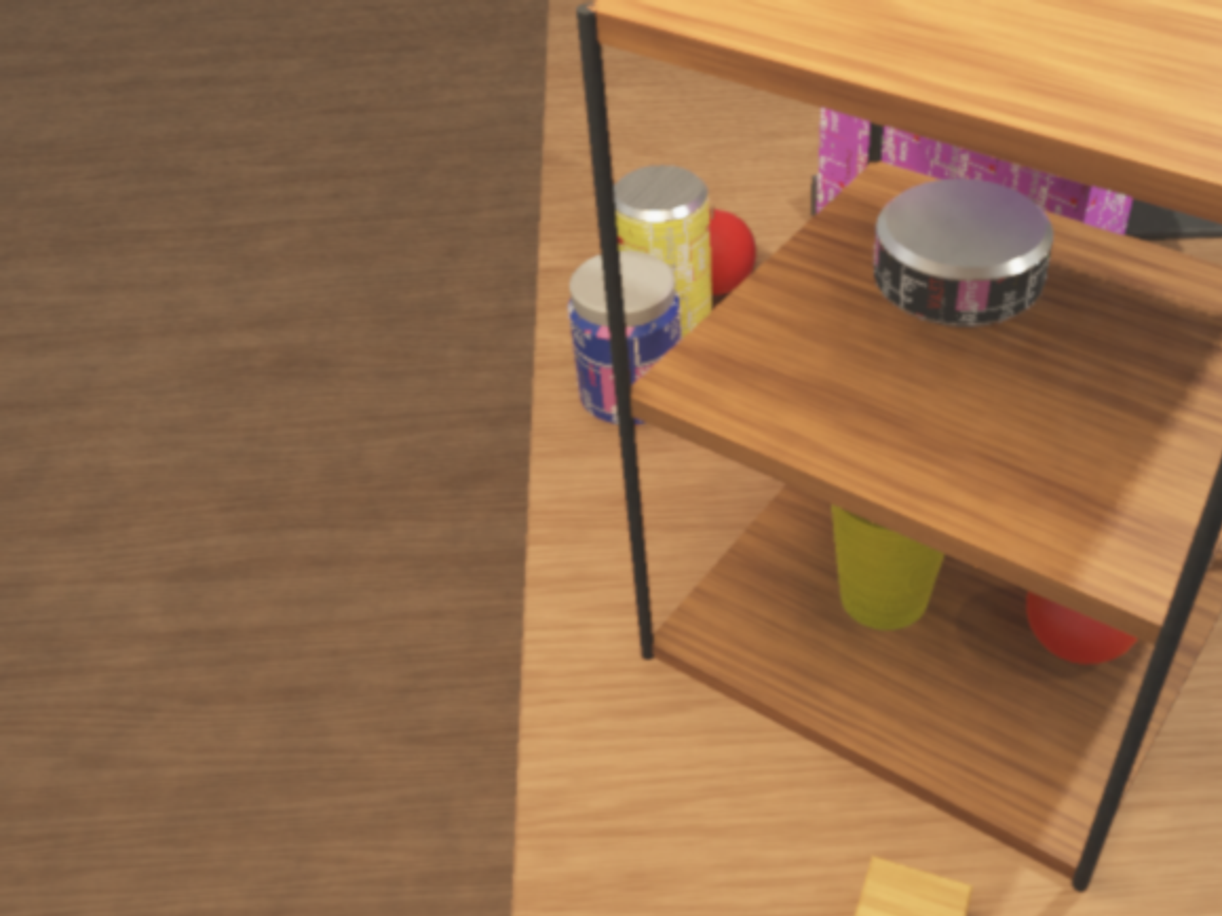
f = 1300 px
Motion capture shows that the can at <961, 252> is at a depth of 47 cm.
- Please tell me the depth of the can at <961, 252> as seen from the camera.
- 47 cm
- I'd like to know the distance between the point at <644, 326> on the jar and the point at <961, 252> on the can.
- 20 cm
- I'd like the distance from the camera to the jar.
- 63 cm
